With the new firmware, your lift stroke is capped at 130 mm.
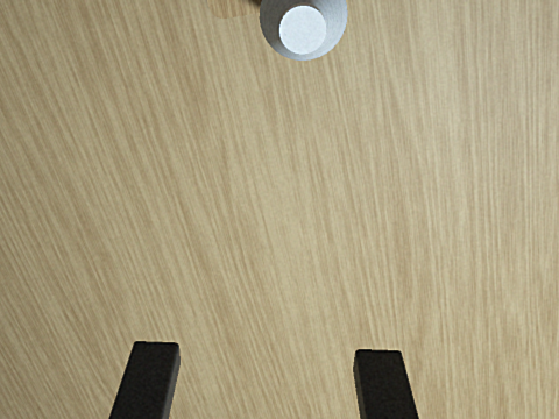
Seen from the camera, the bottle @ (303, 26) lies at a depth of 352 mm.
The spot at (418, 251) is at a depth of 637 mm.
